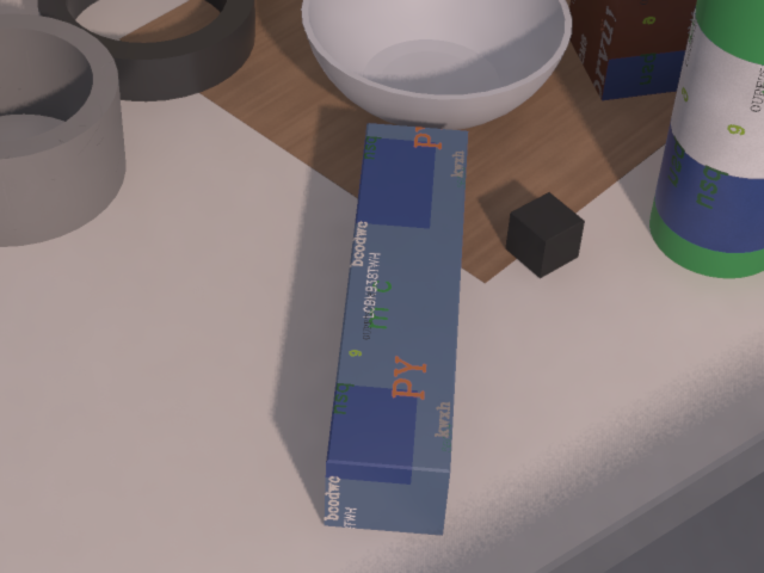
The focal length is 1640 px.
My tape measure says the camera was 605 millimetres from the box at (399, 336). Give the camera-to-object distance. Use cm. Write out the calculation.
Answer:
Distance ≈ 60.5 cm (as stated)
Answer: 60.5 cm
